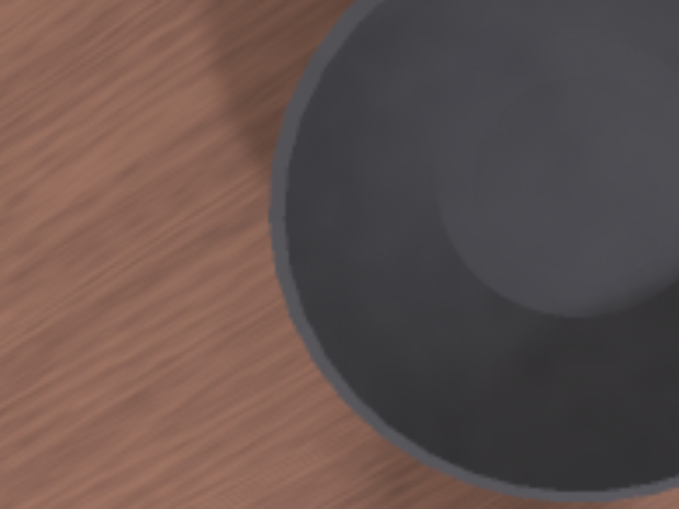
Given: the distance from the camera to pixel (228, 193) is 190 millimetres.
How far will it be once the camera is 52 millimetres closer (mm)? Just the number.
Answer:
138
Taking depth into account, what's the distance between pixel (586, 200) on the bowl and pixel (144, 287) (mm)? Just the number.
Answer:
81
